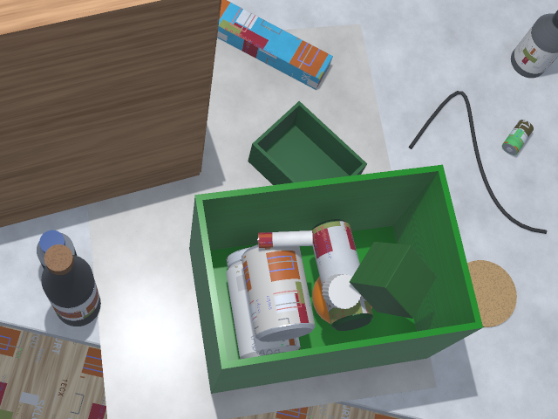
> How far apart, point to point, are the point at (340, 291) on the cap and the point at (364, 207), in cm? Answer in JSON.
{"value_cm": 15.1}
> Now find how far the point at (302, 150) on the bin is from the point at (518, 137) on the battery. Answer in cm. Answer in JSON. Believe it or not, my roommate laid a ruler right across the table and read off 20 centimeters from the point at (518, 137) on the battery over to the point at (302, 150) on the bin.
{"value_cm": 20}
